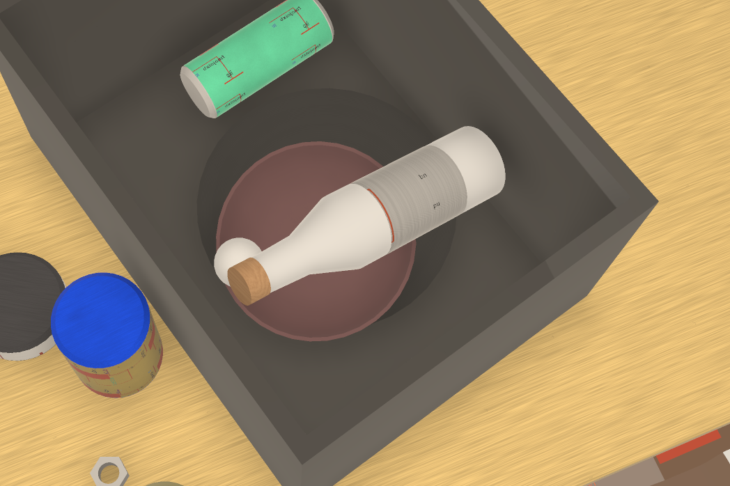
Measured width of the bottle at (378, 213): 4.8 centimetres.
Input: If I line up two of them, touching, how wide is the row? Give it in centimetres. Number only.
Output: 9.6
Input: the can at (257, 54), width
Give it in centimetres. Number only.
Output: 4.3
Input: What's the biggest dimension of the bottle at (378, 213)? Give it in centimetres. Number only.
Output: 19.5
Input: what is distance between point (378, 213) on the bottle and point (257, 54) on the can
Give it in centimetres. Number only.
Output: 18.9
